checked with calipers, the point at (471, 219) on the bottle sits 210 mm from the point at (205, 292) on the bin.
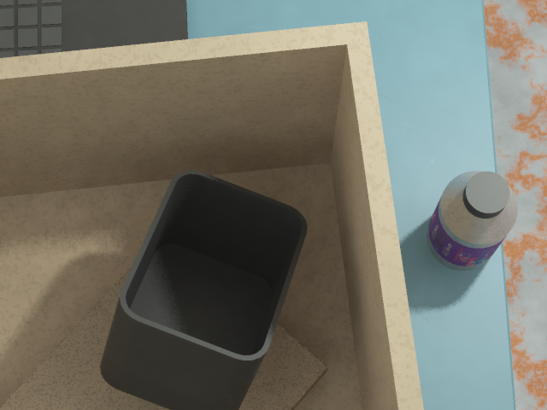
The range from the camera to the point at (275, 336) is 885 mm.
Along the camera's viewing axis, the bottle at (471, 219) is 840 mm out.
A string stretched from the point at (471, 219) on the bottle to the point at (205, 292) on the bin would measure 210 mm.
